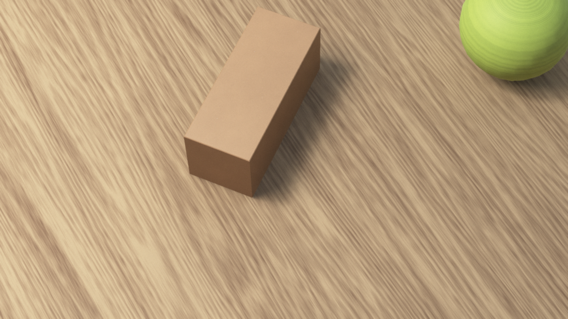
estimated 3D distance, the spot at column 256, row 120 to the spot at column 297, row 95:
52 millimetres
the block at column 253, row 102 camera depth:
788 millimetres
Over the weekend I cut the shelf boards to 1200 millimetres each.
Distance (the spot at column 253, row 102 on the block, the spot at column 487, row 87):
164 millimetres
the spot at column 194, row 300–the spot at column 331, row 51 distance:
202 millimetres
